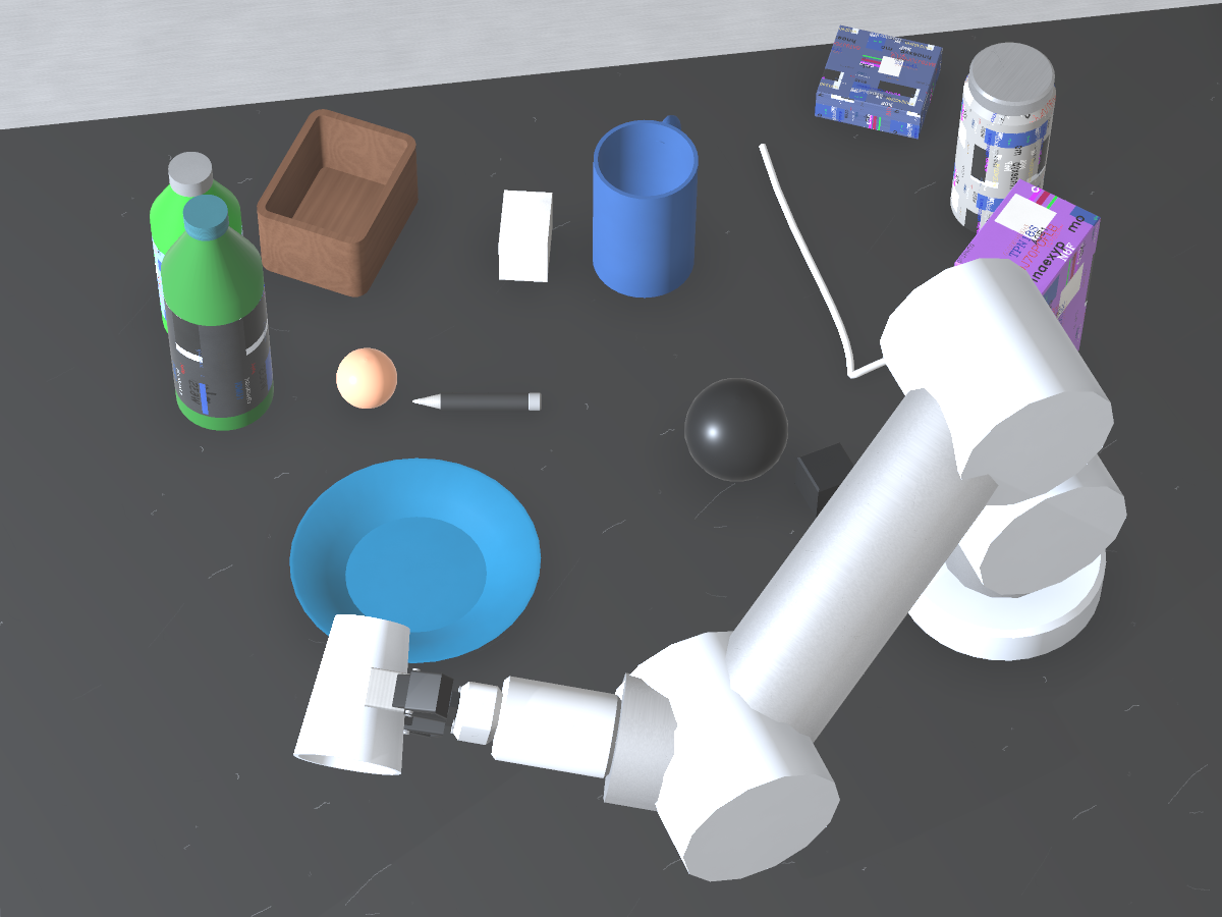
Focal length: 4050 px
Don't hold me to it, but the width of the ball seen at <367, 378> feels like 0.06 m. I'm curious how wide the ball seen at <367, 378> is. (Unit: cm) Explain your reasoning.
Distance from the camera ≈ 283.8 cm
Opposite edges: (336, 378), (396, 378)
Apparent span = 396 - 336 = 60 px
Real span = distance from the camera · apparent span / focal length = 283.8 · 60 / 4050 = 4.2 cm
